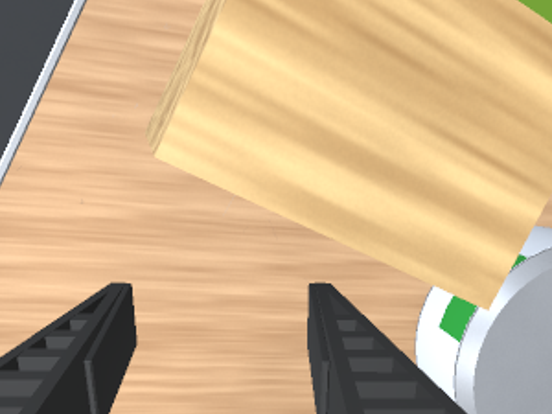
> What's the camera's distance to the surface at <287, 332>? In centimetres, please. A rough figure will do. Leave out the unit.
20
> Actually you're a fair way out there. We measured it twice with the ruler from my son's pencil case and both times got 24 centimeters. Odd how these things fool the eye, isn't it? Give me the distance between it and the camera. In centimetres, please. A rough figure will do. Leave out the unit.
24
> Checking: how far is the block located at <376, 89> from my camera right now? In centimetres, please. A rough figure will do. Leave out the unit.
12
